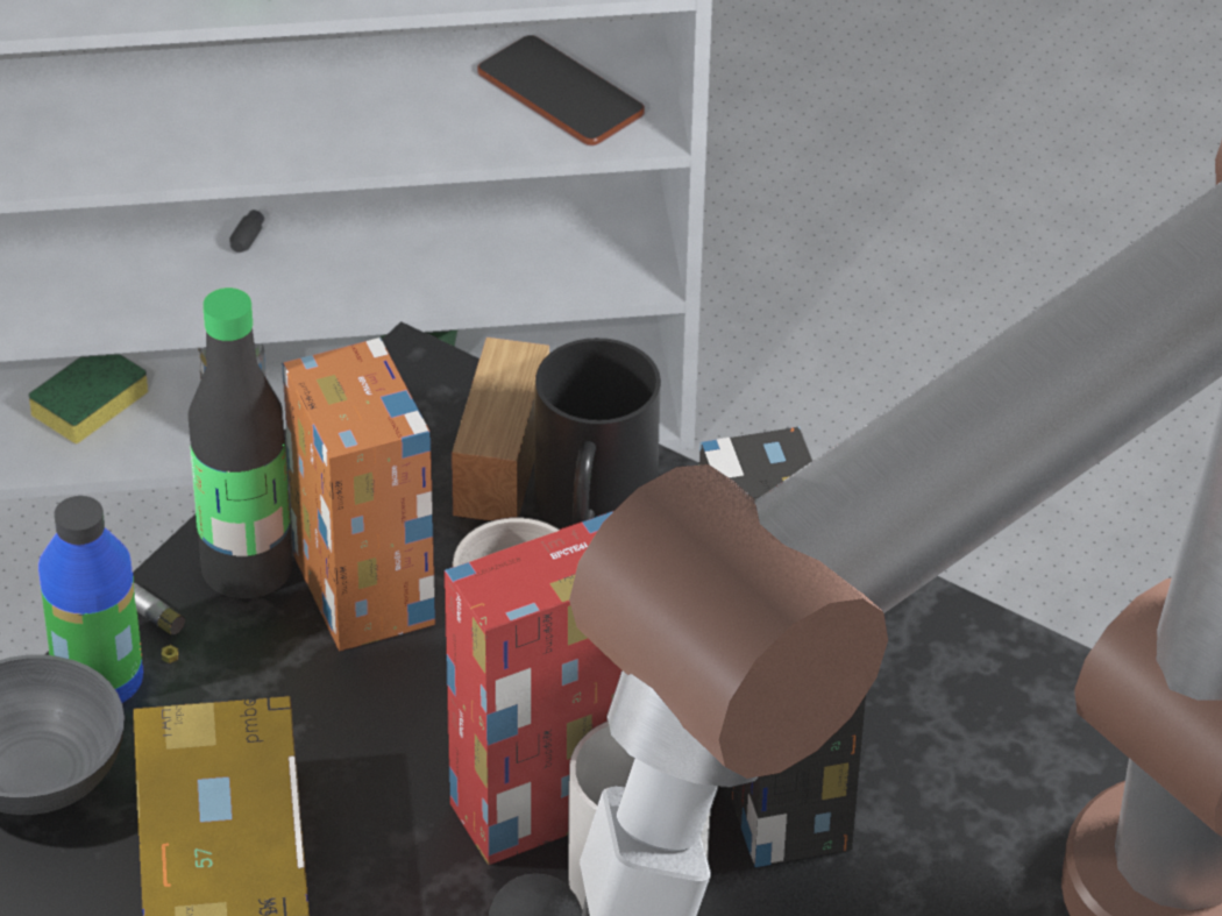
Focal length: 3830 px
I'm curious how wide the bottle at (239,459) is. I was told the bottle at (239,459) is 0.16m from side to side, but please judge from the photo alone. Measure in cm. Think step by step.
Distance from the camera ≈ 241.3 cm
Edges: (191, 446), (284, 439)
Size in the image = √((284 − 191)² + (446 − 439)²) = 93 px
Physical size = distance from the camera × size in the image / focal length = 241.3 × 93 / 3830 = 5.9 cm
